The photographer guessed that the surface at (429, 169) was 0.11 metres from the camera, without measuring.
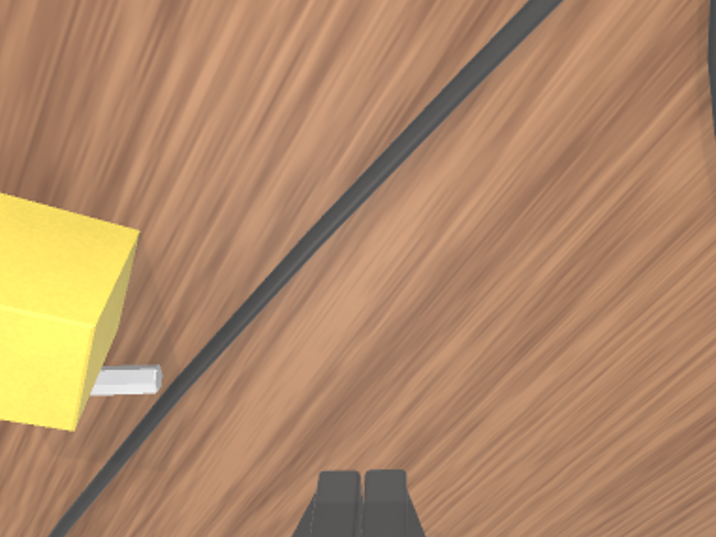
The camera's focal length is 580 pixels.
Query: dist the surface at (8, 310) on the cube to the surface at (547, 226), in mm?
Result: approx 109 millimeters
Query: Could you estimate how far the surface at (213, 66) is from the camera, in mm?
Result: The camera is 110 millimeters from the surface at (213, 66).
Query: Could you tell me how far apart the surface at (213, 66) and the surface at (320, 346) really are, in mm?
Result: 76 millimeters
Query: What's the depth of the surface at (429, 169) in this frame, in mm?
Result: The surface at (429, 169) sits about 124 millimeters away.
